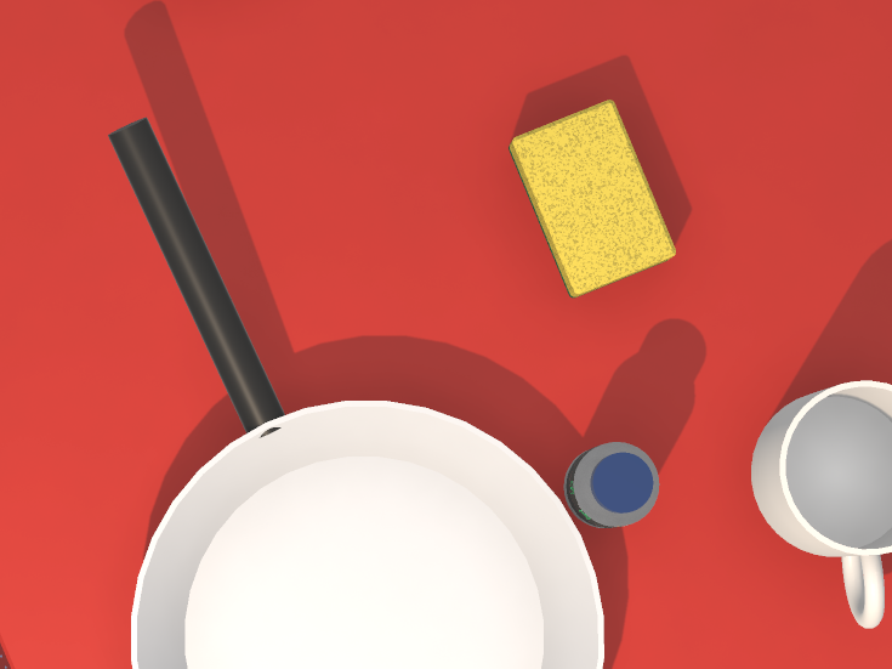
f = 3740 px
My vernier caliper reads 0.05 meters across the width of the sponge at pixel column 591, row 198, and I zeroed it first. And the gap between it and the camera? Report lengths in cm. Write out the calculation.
Real size = 5.0 cm (from the question)
Edge pixels: (539, 220), (644, 176)
Size in pixels = √((644 − 539)² + (220 − 176)²) = 114 px
Distance = focal length × real size / size in pixels = 3740 × 5.0 / 114 = 164.0 cm
